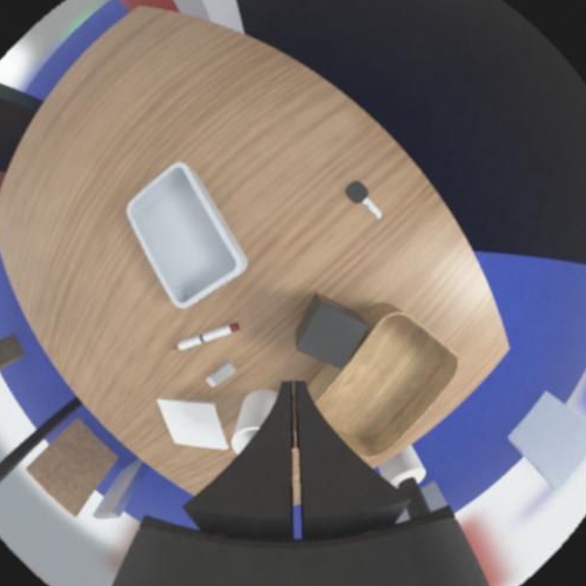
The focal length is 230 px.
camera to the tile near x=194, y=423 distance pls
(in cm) In camera coordinates, the tile near x=194, y=423 has a depth of 29.7 cm.
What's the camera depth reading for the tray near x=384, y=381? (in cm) Measured from the camera, the tray near x=384, y=381 is 28.8 cm away.
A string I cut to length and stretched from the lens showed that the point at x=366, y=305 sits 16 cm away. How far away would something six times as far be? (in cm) That comes to 96 cm.
